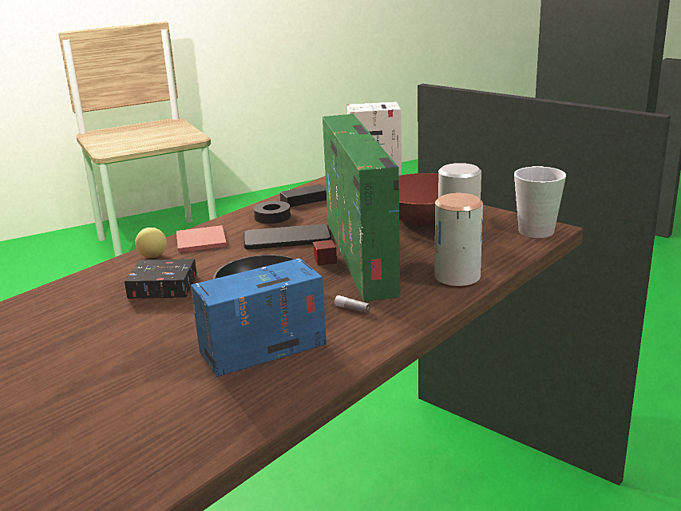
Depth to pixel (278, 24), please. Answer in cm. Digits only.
354.9
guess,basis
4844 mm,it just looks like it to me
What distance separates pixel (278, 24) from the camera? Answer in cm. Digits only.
354.9
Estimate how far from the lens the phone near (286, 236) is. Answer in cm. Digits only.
129.2
